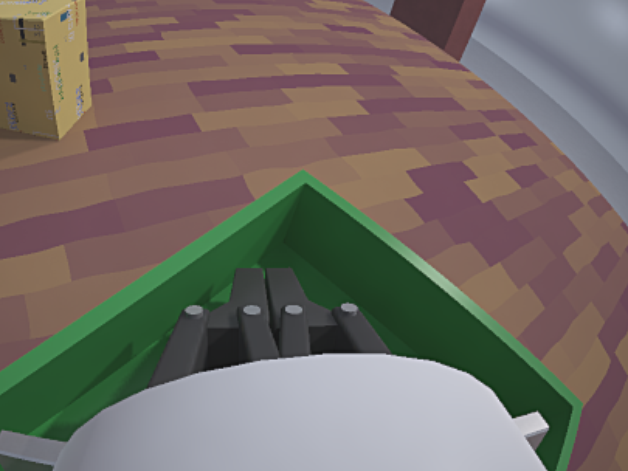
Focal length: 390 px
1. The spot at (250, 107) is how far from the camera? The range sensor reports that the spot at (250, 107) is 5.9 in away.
5.9 in
